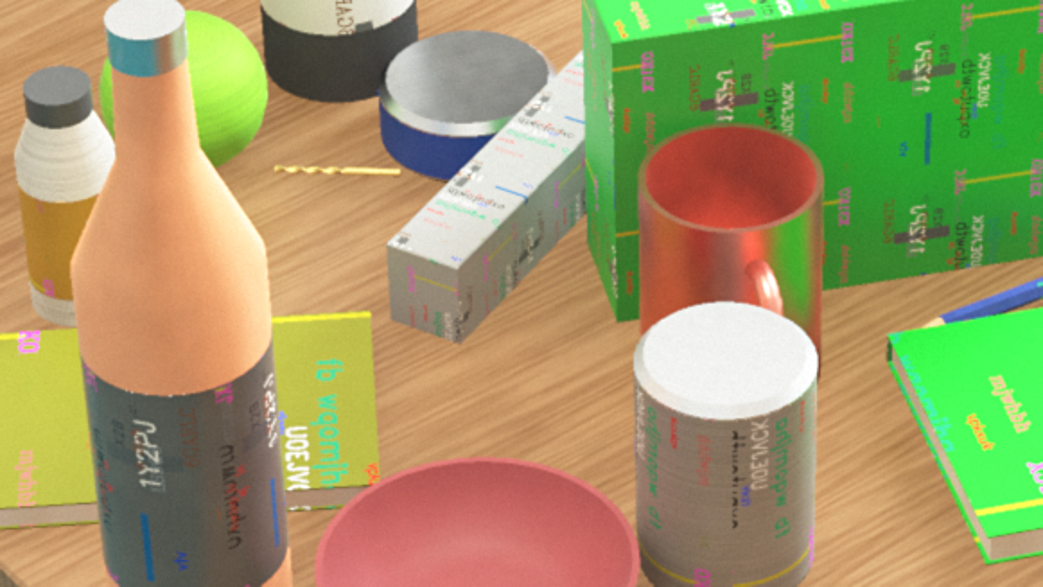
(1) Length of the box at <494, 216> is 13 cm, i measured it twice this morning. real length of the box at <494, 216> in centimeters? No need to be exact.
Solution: You said it's 13 cm.
